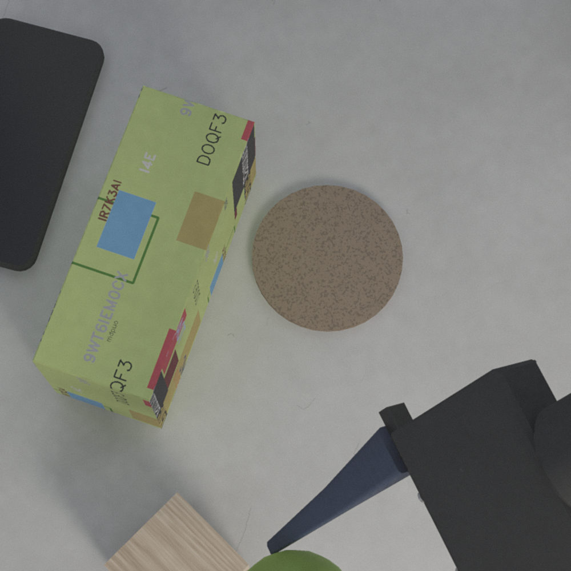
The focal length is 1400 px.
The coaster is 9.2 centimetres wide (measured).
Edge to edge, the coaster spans 9.2 centimetres.
